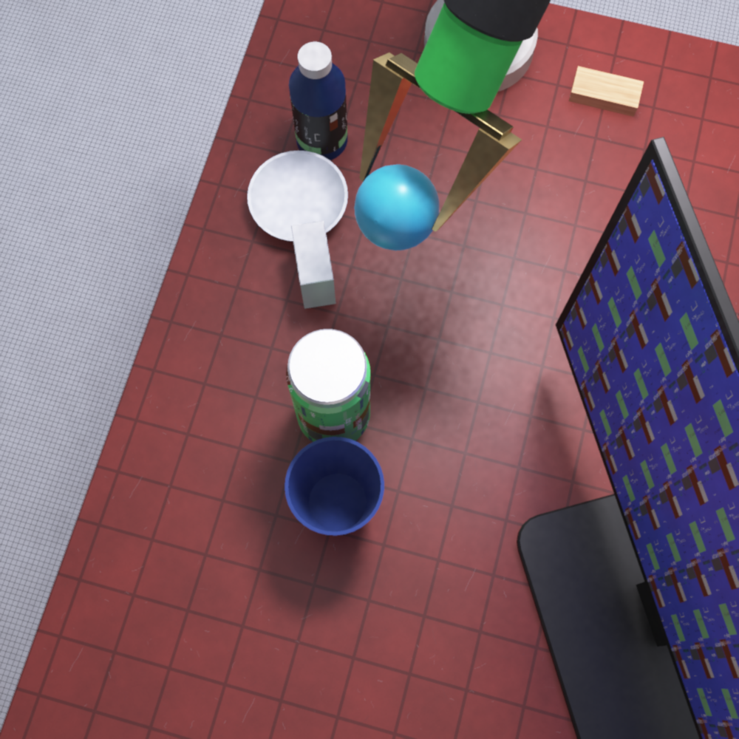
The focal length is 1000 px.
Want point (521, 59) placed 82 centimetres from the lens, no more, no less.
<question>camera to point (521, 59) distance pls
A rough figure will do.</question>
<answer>around 102 centimetres</answer>
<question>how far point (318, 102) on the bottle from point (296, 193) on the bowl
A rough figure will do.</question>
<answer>around 11 centimetres</answer>
